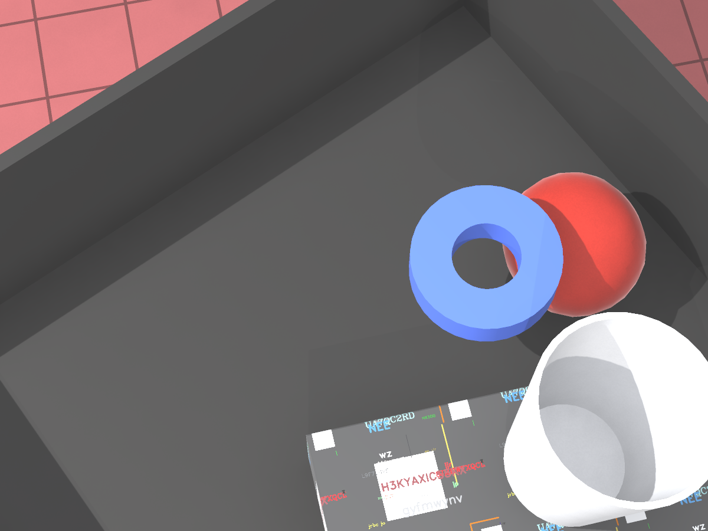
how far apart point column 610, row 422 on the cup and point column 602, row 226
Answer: 9.2 centimeters
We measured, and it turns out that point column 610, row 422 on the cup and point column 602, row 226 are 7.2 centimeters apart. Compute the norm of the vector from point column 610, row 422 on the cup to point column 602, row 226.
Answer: 7.2 centimeters
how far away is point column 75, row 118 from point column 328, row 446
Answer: 14.9 centimeters
